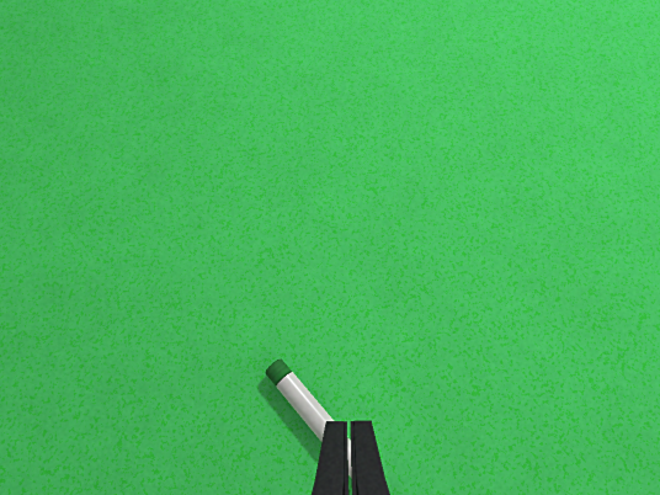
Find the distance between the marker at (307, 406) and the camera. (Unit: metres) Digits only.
0.226
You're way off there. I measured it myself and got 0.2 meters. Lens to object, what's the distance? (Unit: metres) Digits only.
0.2
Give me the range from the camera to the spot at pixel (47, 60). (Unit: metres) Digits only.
0.327
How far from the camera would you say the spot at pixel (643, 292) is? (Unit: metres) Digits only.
0.232
